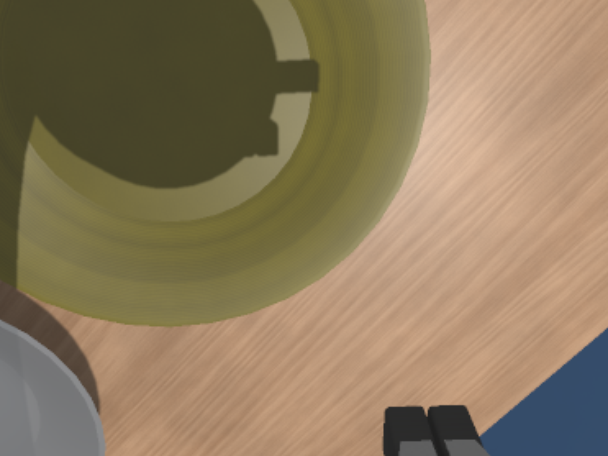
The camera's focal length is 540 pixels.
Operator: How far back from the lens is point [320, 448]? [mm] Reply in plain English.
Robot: Roughly 321 mm.
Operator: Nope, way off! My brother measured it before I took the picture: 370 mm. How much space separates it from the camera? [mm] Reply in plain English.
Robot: Based on your figure, 370 mm.
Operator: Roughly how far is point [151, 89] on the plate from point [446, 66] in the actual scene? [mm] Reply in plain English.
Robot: Straight line: 146 mm.
